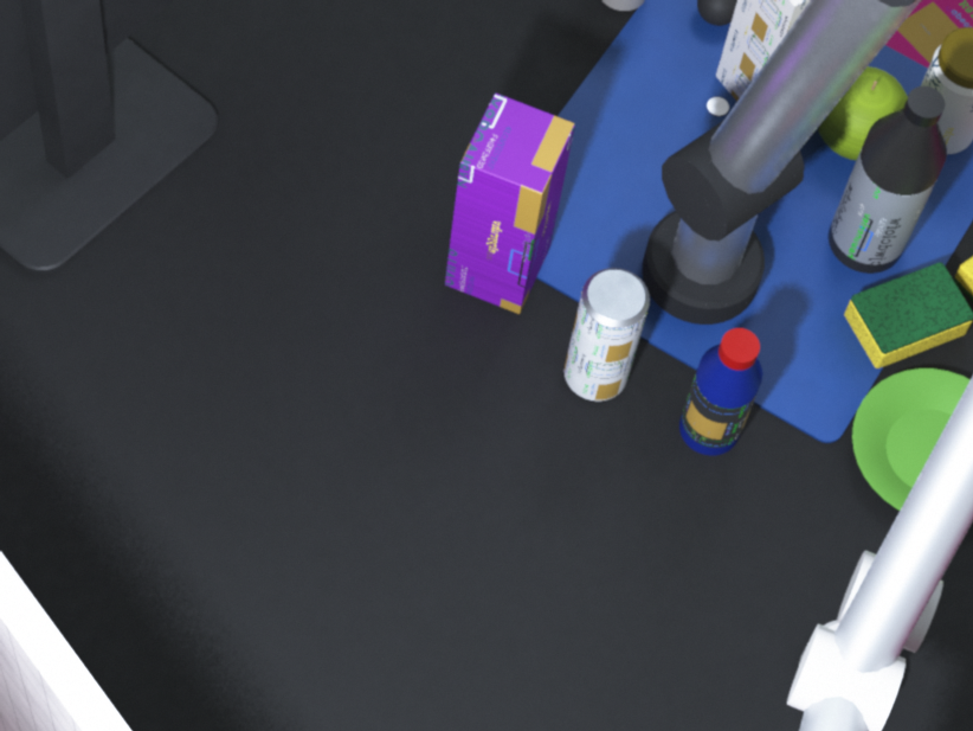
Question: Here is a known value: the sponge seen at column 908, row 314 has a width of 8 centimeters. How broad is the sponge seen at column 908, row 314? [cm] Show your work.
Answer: Physical size = 8.0 cm, as given
Answer: 8.0 cm
